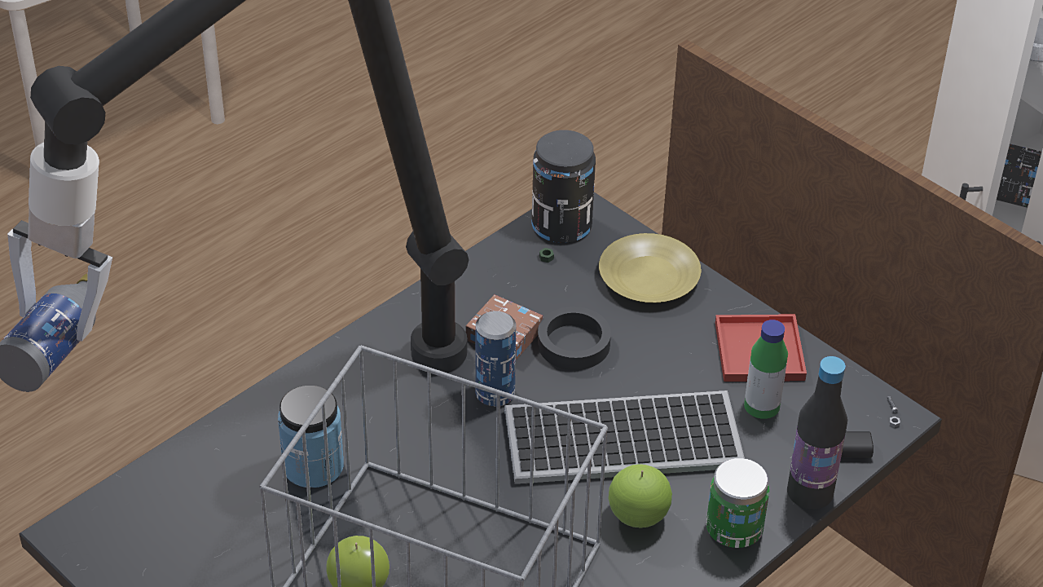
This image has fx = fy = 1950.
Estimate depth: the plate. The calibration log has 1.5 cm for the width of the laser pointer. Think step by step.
Real size ~ 14.5 cm
Edges: (599, 267), (700, 267)
Size in pixels = 700 - 599 = 101 px
Distance from the camera = focal length * real size / size in pixels = 1950 * 14.5 / 101 = 280.0 cm
